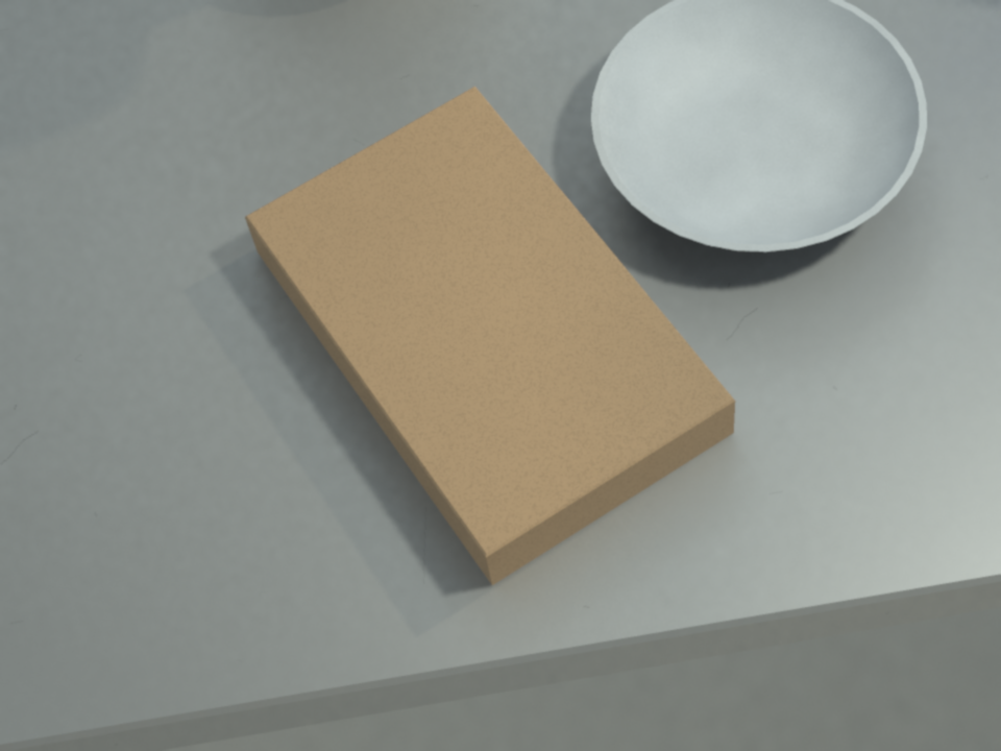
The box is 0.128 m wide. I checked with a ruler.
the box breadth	0.128 m
